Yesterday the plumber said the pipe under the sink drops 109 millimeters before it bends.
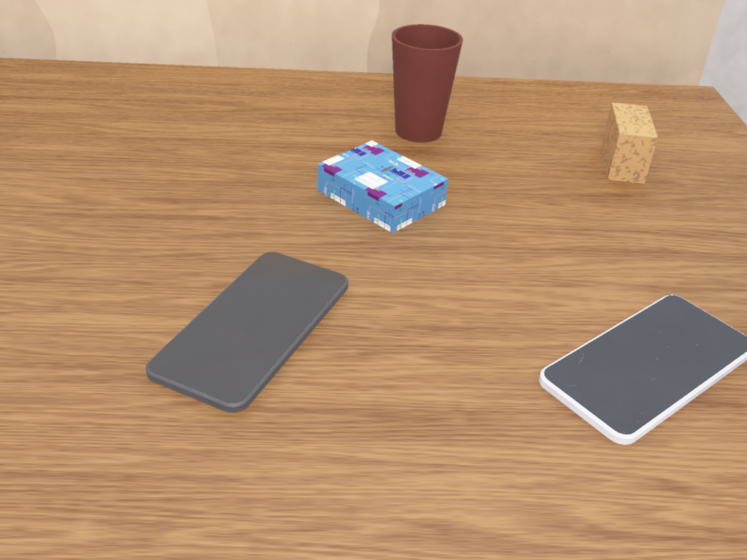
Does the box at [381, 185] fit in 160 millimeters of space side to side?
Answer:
yes
